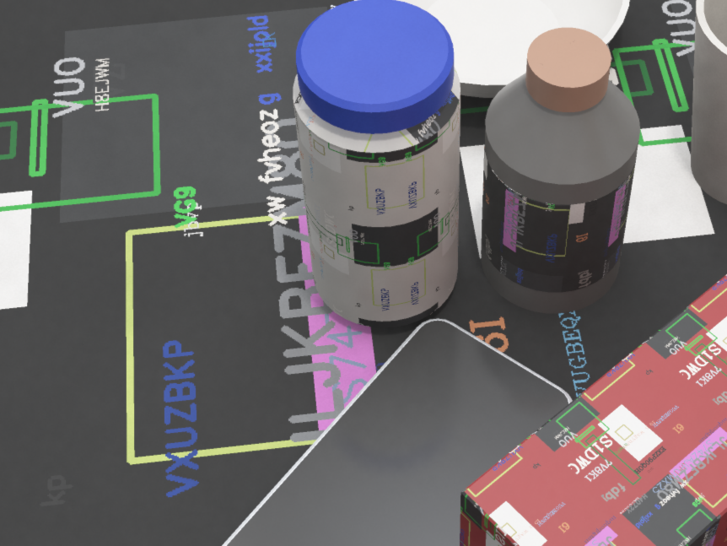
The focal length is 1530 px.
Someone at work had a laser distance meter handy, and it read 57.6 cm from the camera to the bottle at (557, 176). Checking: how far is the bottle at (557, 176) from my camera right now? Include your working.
Distance ≈ 57.6 cm (given)
No estimate is needed, so the answer is 57.6 cm.
